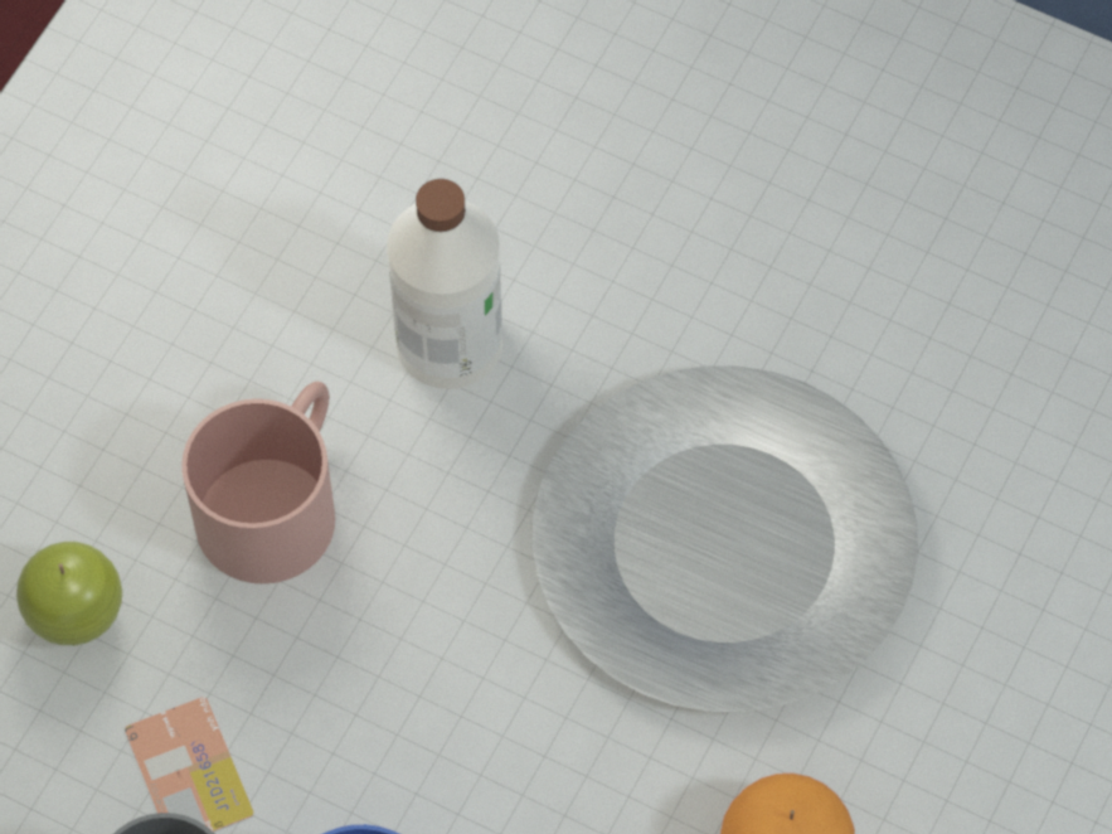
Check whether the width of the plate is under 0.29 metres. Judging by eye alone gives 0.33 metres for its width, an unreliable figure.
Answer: yes
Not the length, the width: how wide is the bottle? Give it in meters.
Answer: 0.07
